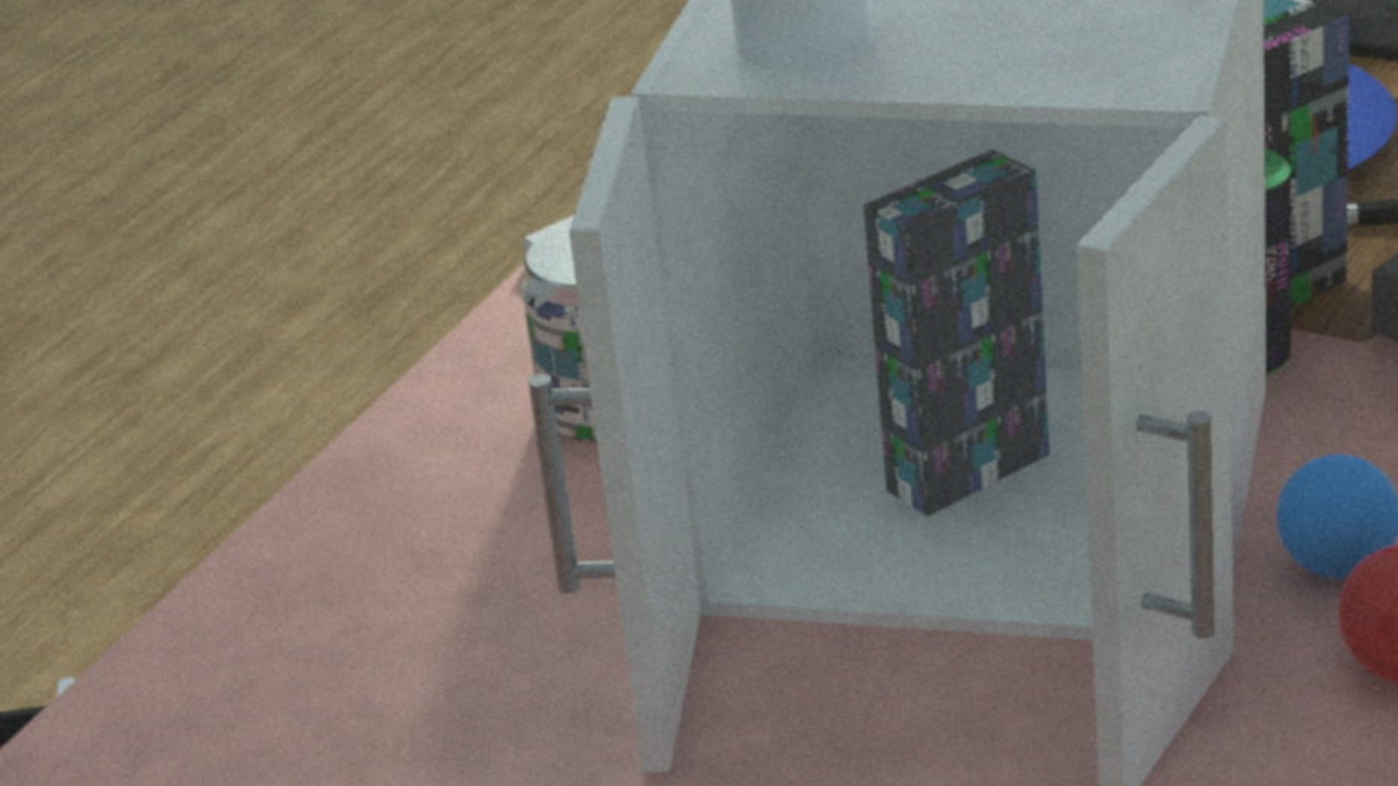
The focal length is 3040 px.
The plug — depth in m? About 1.96 meters.
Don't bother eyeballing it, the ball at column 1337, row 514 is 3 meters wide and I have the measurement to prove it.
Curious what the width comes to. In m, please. About 0.07 meters, going by the photo. Is 3 meters a typo?
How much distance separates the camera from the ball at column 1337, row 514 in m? About 1.59 meters.
